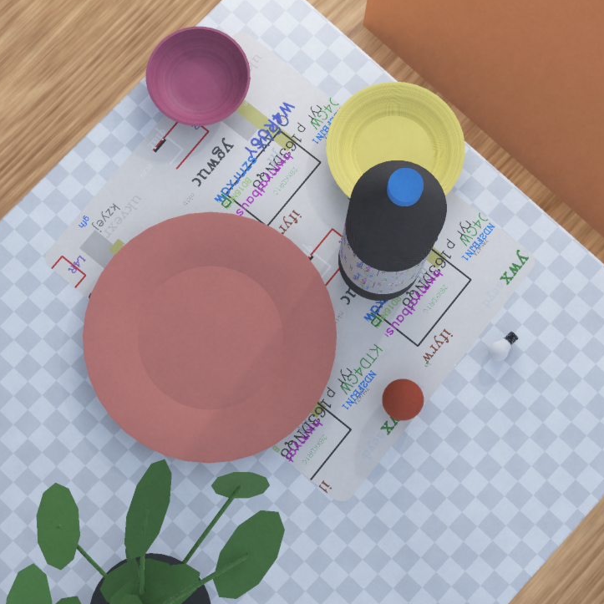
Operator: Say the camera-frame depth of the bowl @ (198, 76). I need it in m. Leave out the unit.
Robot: 1.55
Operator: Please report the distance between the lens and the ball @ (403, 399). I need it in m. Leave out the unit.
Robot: 1.45
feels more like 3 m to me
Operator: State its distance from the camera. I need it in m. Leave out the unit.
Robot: 1.45
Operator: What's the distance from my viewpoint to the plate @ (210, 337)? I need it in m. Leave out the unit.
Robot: 1.5
